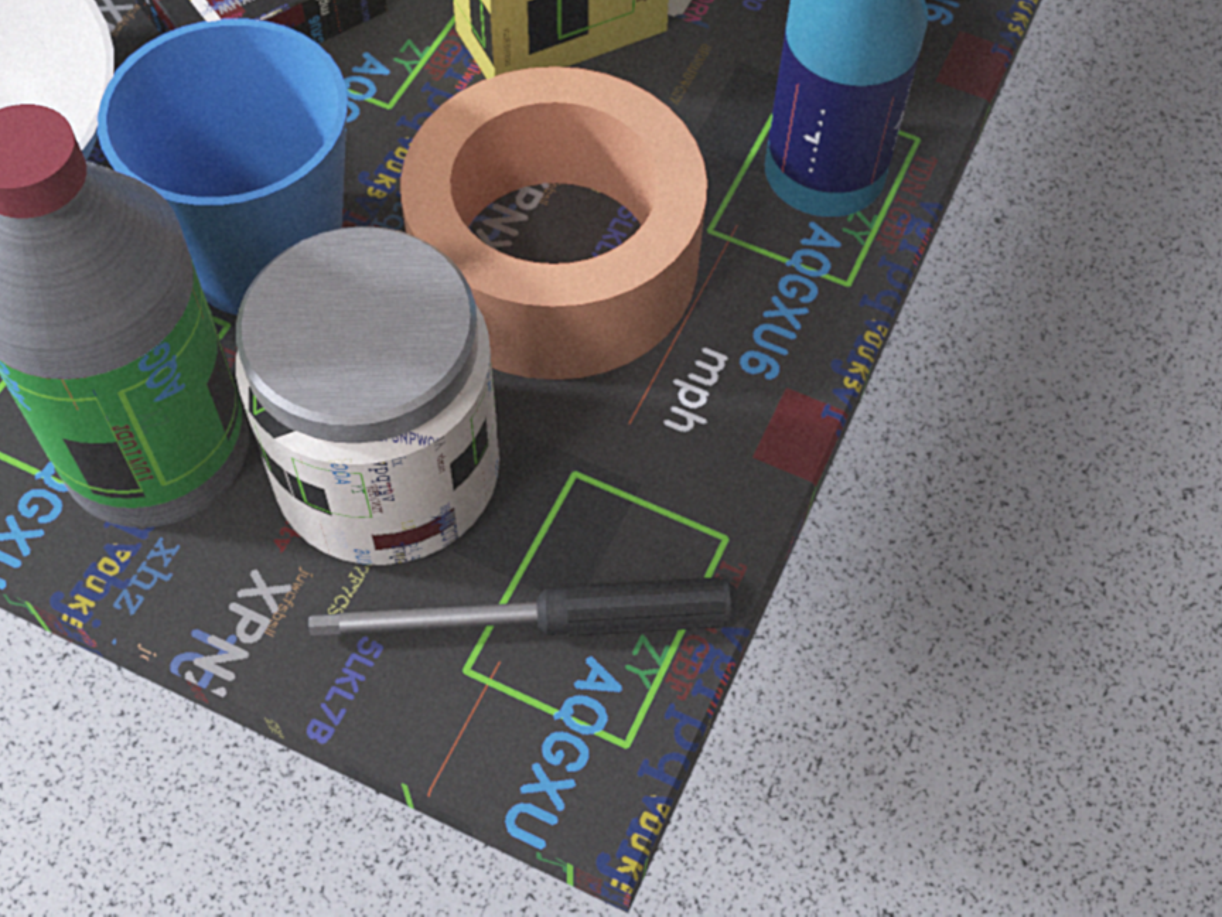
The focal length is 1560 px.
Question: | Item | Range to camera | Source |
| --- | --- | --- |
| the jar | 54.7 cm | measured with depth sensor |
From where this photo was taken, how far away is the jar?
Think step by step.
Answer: Depth ≈ 54.7 cm (as stated)
No estimate is needed, so the answer is 54.7 cm.
